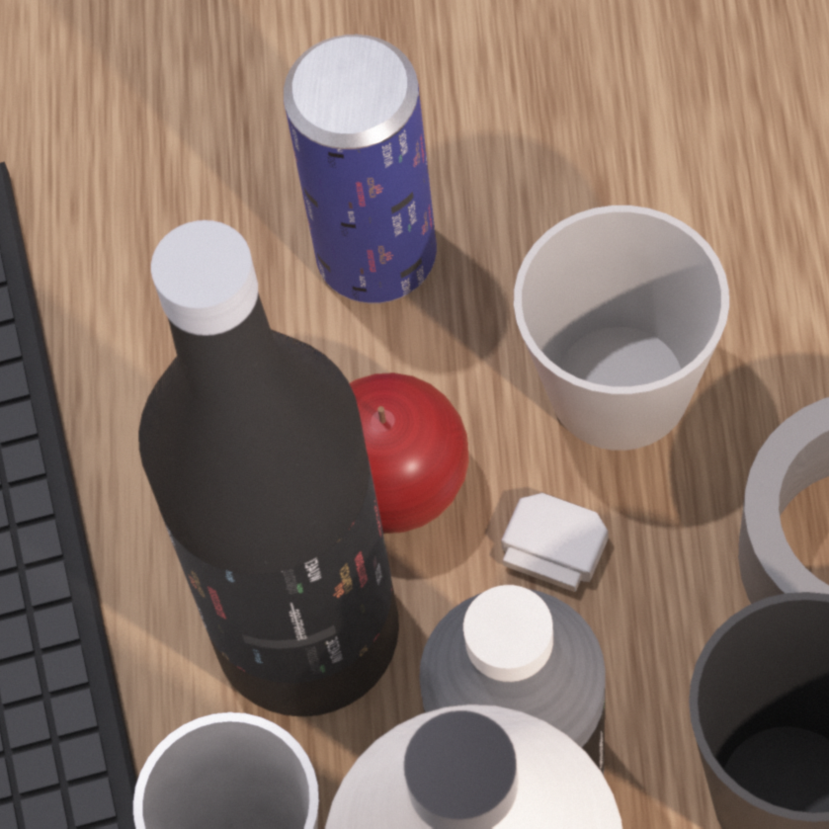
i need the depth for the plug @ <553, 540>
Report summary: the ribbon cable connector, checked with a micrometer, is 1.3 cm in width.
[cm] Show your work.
Actual span ≈ 3.9 cm
Edges: (509, 524), (599, 557)
Apparent span = sqrt((599 - 509)^2 + (557 - 524)^2) = 96 px
Focal length ≈ 2470 px
Distance from the camera = focal length * actual span / apparent span = 2470 * 3.9 / 96 = 100.3 cm
